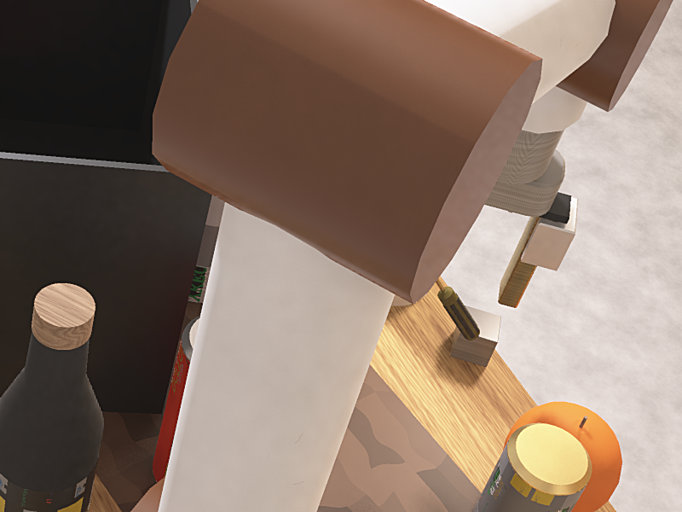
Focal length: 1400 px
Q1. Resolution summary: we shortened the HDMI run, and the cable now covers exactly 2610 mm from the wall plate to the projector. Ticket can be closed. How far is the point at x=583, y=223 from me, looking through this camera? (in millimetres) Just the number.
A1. 2291

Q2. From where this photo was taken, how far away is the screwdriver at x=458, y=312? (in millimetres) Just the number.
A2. 933

